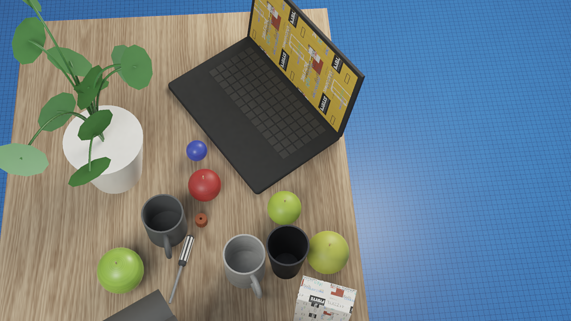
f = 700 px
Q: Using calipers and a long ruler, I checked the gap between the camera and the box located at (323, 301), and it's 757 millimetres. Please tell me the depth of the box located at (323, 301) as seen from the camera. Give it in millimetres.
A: 757 millimetres
